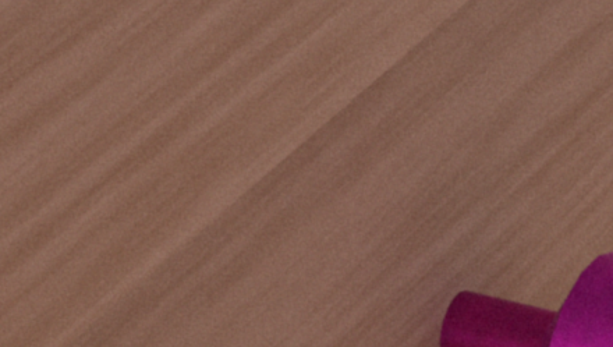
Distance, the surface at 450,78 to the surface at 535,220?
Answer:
Straight line: 0.038 m.
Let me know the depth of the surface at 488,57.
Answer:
It's 0.531 m away.
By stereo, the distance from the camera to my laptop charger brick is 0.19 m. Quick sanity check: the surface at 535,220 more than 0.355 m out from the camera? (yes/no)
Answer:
Yes.
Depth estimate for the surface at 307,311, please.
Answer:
That's 0.5 m.
